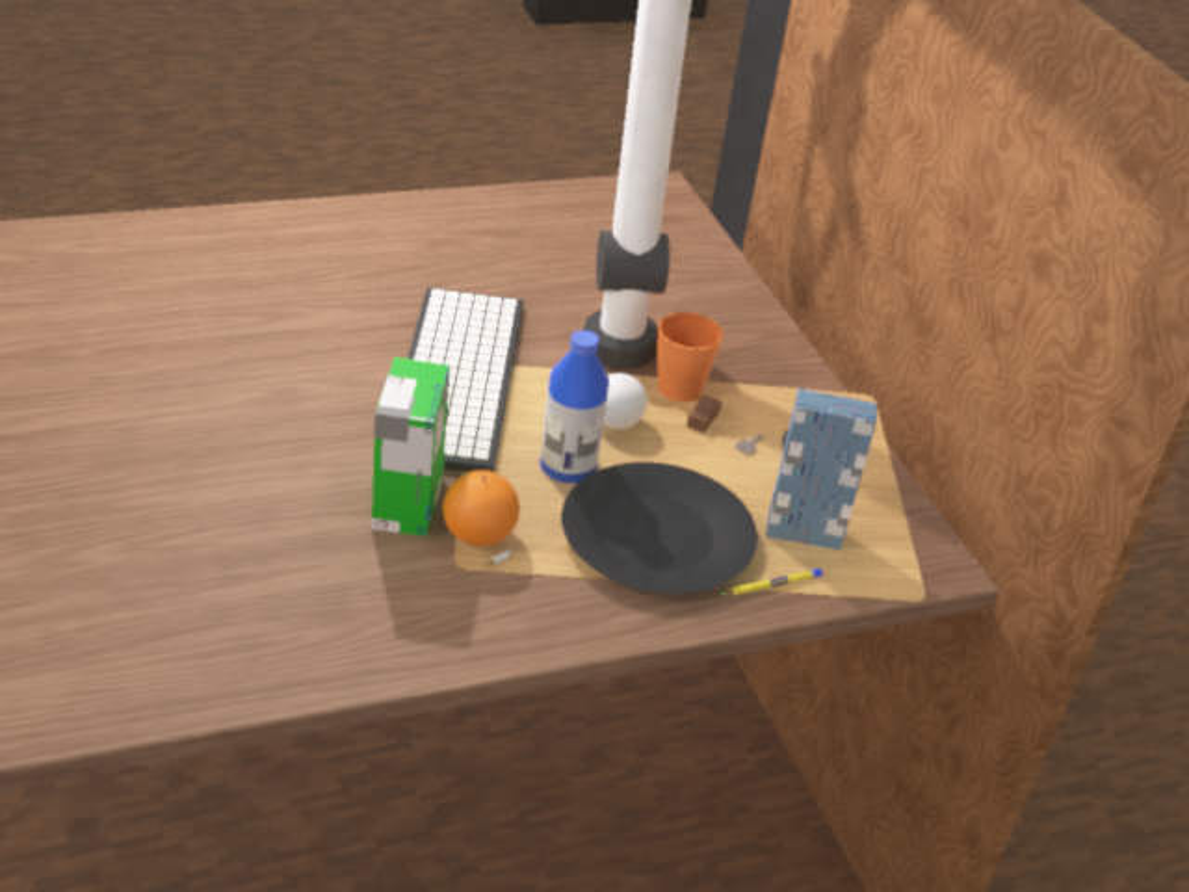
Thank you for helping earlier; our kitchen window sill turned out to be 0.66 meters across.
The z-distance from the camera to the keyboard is 1.95 meters.
